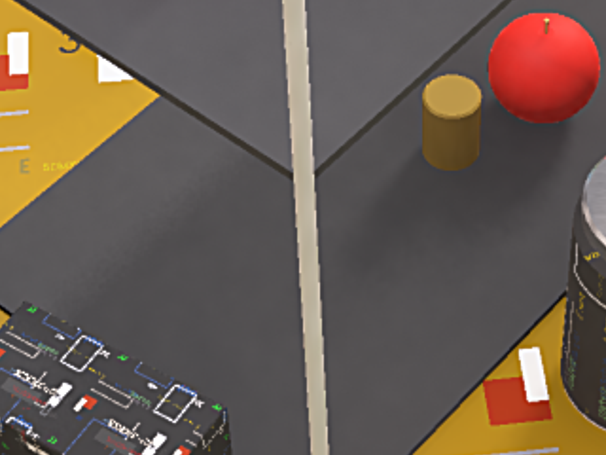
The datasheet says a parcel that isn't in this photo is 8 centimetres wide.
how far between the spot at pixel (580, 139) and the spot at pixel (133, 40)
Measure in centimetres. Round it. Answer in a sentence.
The Euclidean distance from the spot at pixel (580, 139) to the spot at pixel (133, 40) measures 41 centimetres.
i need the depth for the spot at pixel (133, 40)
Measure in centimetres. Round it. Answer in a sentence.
Relative to the camera, the spot at pixel (133, 40) sits at a depth of 96 centimetres.
